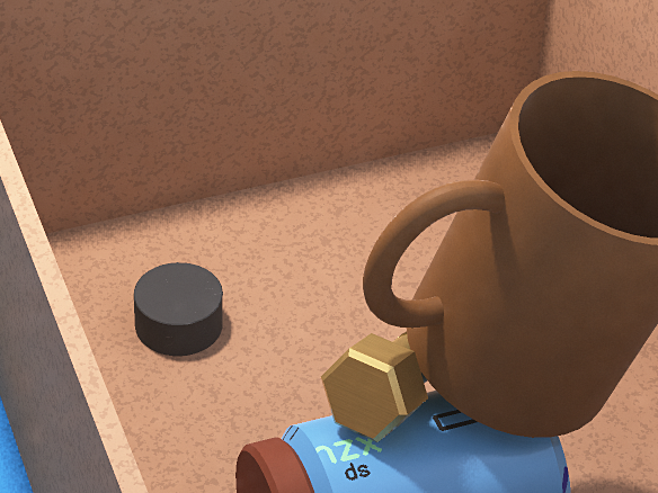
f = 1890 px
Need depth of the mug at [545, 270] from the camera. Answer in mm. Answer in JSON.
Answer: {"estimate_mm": 626}
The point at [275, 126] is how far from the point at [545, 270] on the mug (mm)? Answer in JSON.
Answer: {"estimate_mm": 286}
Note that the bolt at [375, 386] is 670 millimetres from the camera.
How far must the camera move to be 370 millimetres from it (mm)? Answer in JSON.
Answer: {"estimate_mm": 300}
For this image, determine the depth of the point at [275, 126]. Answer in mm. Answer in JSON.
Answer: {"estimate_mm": 887}
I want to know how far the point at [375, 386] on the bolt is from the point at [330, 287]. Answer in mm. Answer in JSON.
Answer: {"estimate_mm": 194}
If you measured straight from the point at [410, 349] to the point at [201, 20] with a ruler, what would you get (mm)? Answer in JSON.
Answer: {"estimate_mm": 211}
